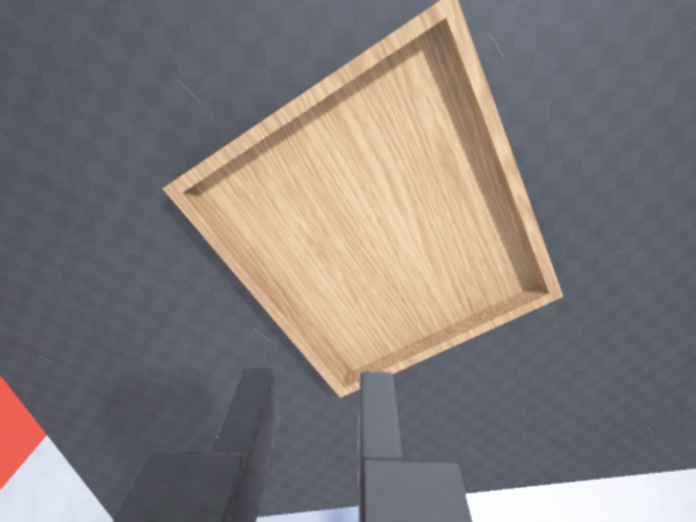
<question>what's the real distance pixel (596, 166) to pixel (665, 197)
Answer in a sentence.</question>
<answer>The segment joining pixel (596, 166) and pixel (665, 197) has a length of 2.2 inches.</answer>
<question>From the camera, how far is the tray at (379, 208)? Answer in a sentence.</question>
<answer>In camera coordinates, the tray at (379, 208) has a depth of 8.3 inches.</answer>
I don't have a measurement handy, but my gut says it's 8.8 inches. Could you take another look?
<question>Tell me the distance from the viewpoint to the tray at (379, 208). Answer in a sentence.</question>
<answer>Seen from the camera, the tray at (379, 208) lies at a depth of 8.3 inches.</answer>
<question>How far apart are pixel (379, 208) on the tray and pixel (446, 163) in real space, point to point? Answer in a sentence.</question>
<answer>Taking depth into account, pixel (379, 208) on the tray and pixel (446, 163) are 1.8 inches apart.</answer>
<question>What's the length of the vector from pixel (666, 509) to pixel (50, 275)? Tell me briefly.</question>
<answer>The Euclidean distance from pixel (666, 509) to pixel (50, 275) measures 99 inches.</answer>
